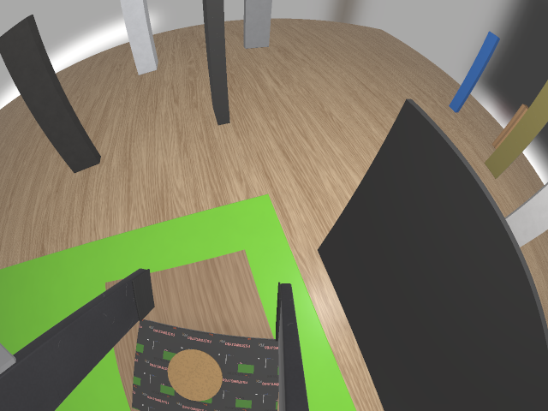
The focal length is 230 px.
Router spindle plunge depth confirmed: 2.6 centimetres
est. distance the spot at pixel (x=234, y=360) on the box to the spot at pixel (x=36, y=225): 177.3 centimetres
